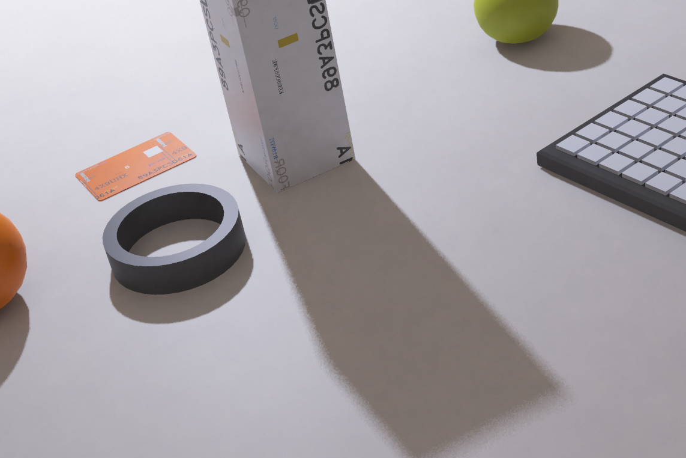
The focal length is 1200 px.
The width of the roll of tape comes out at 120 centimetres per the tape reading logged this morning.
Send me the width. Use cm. Roughly 9.3 centimetres. The 120 centimetres figure must have the wrong number or unit.
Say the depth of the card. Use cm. 94.6 centimetres
